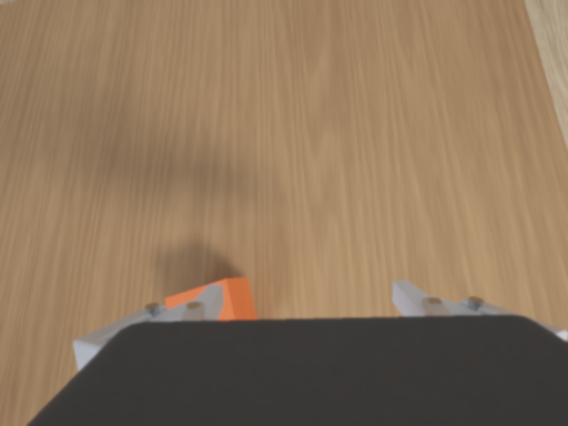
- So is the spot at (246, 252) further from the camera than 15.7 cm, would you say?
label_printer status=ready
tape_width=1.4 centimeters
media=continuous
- yes
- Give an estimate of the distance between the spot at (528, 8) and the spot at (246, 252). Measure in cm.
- 183.6 cm
